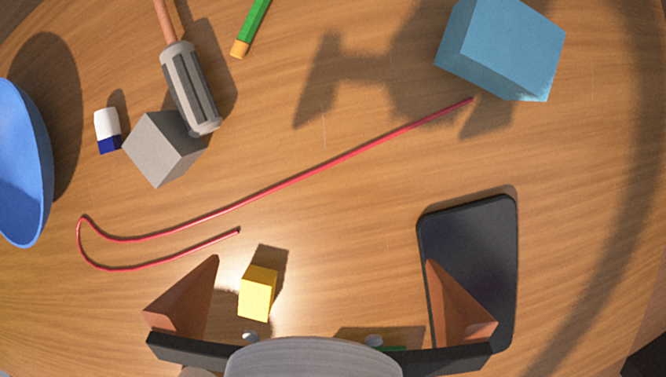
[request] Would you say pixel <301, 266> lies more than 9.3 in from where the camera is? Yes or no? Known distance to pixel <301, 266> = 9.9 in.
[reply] Yes.
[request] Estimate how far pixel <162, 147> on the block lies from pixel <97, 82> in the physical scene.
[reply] 5 in.
